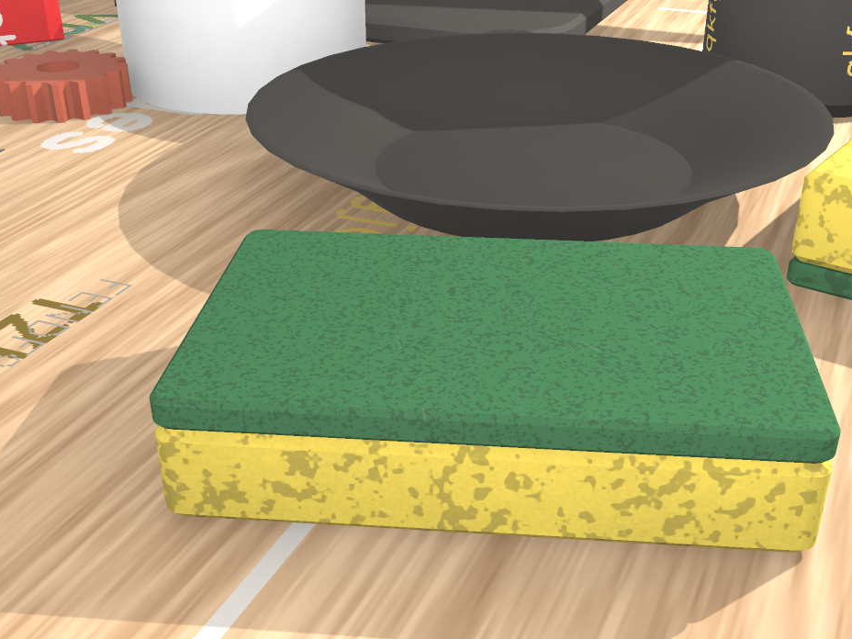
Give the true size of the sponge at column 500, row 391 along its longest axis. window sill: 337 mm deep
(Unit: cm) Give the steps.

Depth ≈ 18.6 cm
Edges: (168, 363), (830, 403)
Span in pixels = √((830 - 168)² + (403 - 363)²) = 663 px
Focal length ≈ 1140 px
Real span = depth × span in pixels / focal length = 18.6 × 663 / 1140 = 10.8 cm
